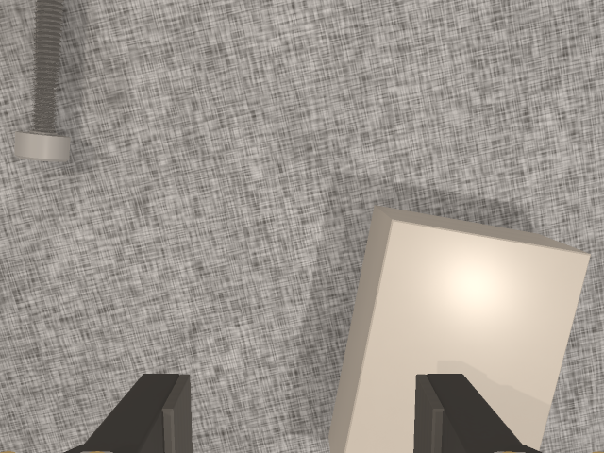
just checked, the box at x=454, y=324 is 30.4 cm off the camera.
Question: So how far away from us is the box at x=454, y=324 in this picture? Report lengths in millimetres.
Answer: 304

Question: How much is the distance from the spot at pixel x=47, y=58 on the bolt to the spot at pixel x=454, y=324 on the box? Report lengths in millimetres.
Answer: 280

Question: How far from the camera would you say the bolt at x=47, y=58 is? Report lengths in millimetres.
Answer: 325

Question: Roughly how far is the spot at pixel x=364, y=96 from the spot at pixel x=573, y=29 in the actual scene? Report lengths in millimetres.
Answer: 137

